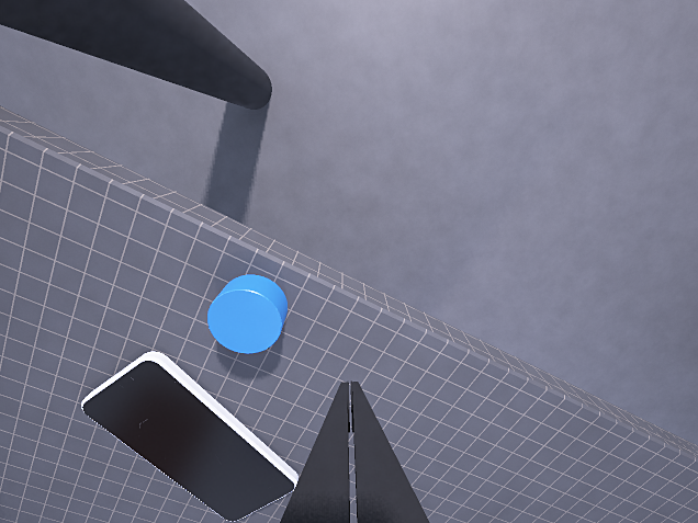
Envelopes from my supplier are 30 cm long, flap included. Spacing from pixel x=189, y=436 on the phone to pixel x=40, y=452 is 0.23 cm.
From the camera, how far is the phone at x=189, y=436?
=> Approximately 22.2 cm
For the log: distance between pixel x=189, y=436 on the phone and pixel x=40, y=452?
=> It looks closer to 11.8 cm, so I'd double-check that 0.23 cm.
